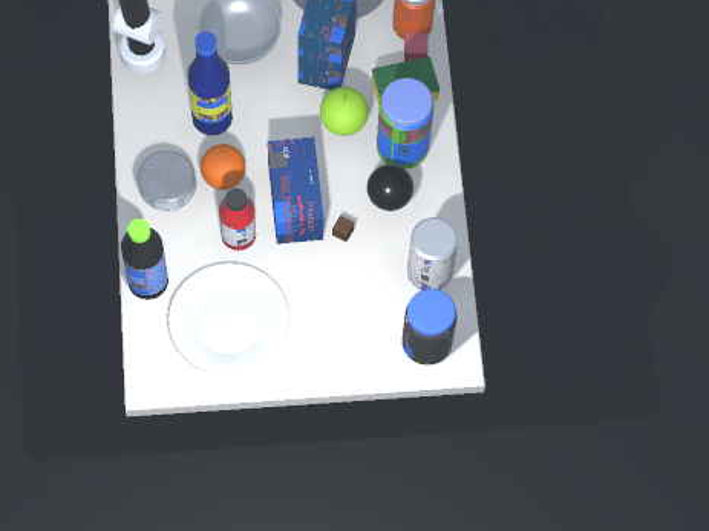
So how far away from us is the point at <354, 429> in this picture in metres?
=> In camera coordinates, the point at <354, 429> has a depth of 3.74 m.
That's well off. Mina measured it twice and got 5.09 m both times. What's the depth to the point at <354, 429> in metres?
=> In camera coordinates, the point at <354, 429> has a depth of 5.09 m.
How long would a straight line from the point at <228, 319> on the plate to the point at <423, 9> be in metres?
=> In the real scene, the point at <228, 319> on the plate and the point at <423, 9> are separated by 0.74 m, point to point.
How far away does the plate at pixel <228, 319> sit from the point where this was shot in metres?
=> Relative to the camera, the plate at pixel <228, 319> sits at a depth of 4.05 m.
